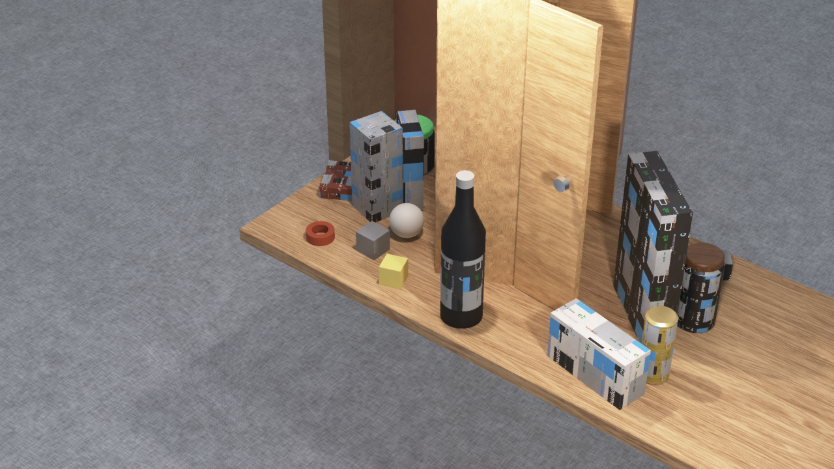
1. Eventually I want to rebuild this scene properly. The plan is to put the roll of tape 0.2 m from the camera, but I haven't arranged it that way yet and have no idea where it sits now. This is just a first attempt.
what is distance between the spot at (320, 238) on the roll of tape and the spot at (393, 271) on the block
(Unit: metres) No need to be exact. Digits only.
0.2
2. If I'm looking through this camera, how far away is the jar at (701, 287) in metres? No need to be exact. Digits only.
2.3
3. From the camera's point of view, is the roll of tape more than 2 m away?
yes
